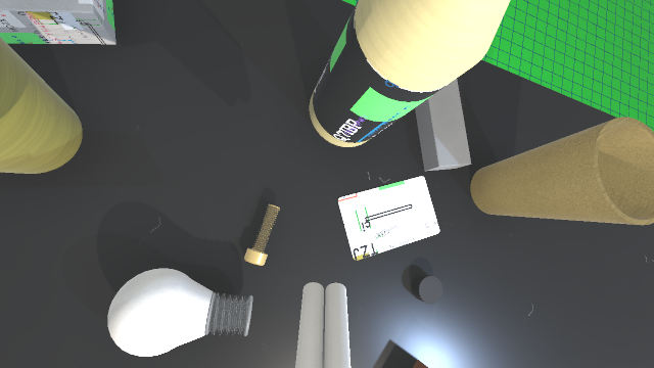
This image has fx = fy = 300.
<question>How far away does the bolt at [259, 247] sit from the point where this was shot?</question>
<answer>About 0.221 m</answer>
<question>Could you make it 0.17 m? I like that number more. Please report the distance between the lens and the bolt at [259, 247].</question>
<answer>About 0.221 m</answer>
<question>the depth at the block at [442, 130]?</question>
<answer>About 0.261 m</answer>
